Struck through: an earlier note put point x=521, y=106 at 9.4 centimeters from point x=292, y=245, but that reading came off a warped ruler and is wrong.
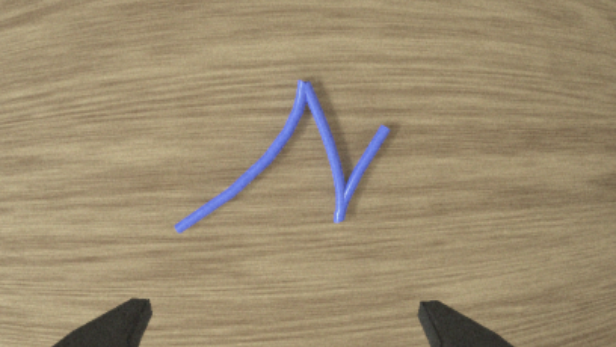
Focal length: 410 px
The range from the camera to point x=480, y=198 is 23.5 centimeters.
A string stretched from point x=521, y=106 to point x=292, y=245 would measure 16.1 centimeters.
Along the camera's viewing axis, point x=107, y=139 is 20.4 centimeters out.
